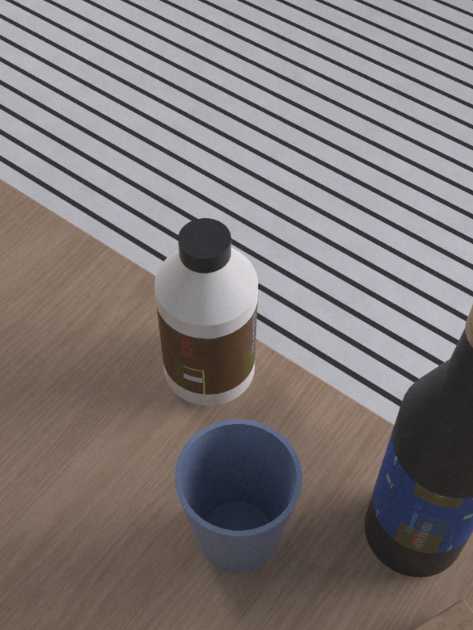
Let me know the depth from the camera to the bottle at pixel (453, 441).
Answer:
About 40.4 centimeters.
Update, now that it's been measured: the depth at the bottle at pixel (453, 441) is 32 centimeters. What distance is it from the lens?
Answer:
32 centimeters.
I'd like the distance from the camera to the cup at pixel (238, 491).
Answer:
About 42.8 centimeters.
